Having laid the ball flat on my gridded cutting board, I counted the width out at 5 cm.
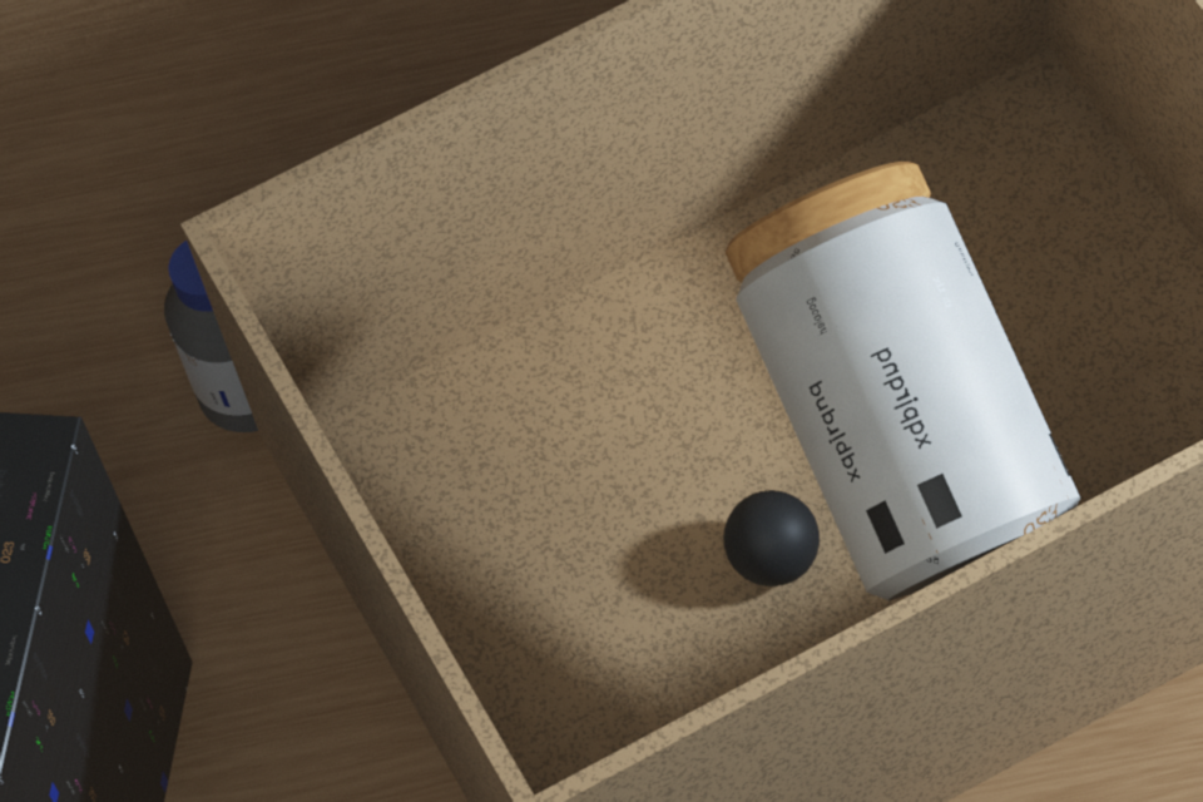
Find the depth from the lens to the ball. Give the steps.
Actual size ≈ 5.0 cm (as stated)
Edges: (723, 538), (818, 538)
Size in pixels = 818 − 723 = 95 px
Focal length ≈ 3850 px
Distance from the camera = focal length × actual size ÷ size in pixels = 3850 × 5.0 ÷ 95 = 202.6 cm
